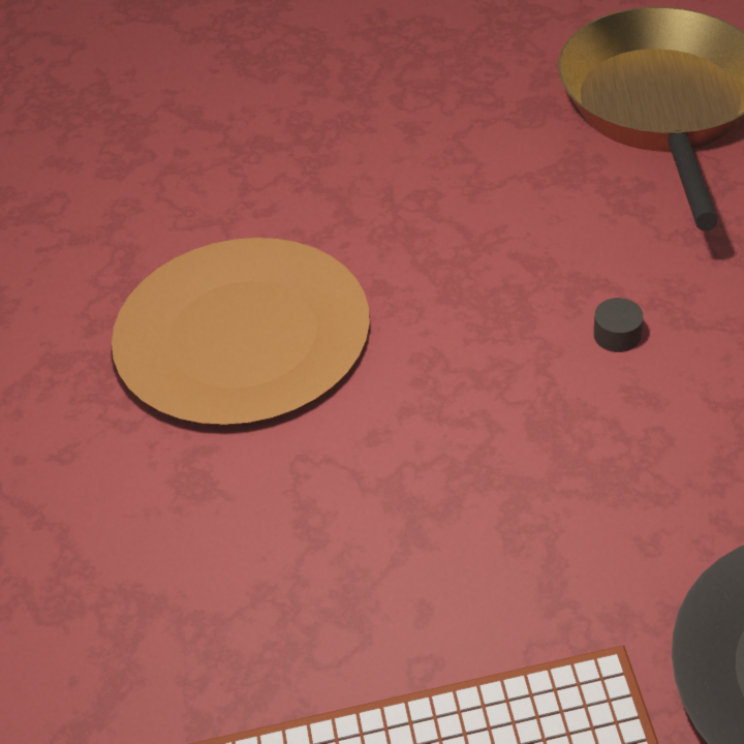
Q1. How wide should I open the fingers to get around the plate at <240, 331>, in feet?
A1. 0.8 feet

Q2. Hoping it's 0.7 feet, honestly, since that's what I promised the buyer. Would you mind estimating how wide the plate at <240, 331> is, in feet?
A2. 0.8 feet

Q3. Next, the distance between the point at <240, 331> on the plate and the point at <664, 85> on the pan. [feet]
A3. 2 feet

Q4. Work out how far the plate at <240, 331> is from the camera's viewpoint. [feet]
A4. 4.3 feet

